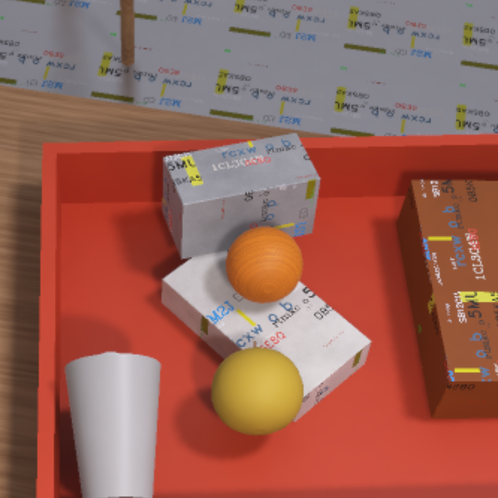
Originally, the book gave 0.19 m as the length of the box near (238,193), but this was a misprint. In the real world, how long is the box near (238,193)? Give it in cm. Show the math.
Depth ≈ 106.1 cm
Edge pixels: (164, 209), (318, 181)
Apparent size = sqrt((318 - 164)^2 + (209 - 181)^2) = 157 px
Focal length ≈ 1190 px
Real size = depth * apparent size / focal length = 106.1 * 157 / 1190 = 14.0 cm
